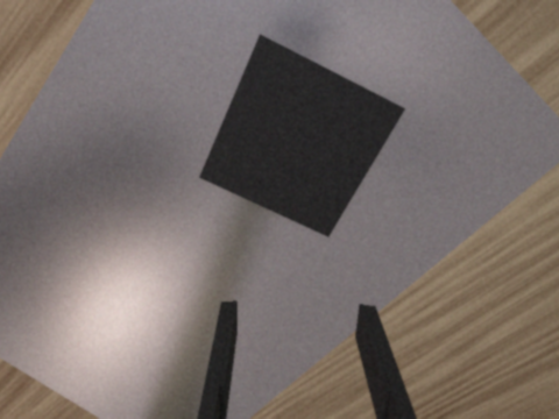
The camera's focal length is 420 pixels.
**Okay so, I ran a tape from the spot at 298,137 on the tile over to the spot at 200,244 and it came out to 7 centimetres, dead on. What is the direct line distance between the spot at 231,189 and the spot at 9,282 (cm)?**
13 cm

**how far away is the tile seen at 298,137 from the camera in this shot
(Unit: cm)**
17.5 cm

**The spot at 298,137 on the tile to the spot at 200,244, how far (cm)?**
7 cm

